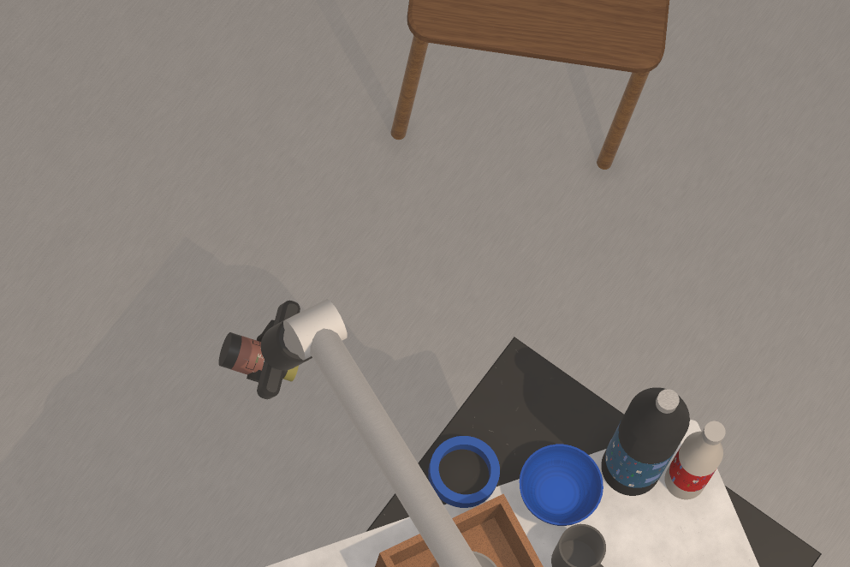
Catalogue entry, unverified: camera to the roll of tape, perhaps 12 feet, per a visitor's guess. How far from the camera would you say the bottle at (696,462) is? 14.8 feet
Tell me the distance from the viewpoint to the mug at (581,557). 15.2 feet
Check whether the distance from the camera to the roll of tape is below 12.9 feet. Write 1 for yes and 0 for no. 0
